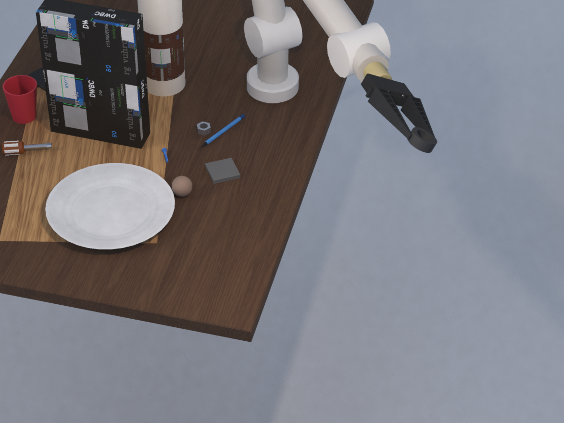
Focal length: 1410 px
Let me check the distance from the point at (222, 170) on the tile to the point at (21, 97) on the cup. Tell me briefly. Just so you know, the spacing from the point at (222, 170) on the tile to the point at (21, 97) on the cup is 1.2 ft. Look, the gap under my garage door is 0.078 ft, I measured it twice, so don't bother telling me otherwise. It comes to 1.2 ft.
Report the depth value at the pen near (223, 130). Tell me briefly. It's 7.9 ft away.
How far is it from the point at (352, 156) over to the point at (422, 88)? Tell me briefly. It comes to 1.1 ft.
